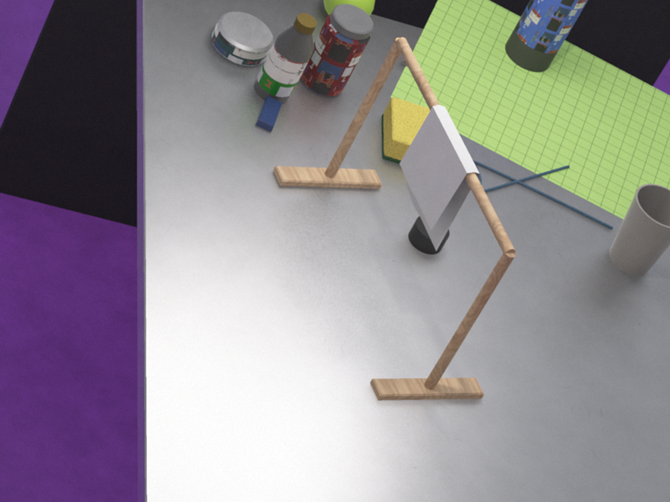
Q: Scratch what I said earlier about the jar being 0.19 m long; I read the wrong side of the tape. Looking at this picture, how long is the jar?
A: 0.14 m
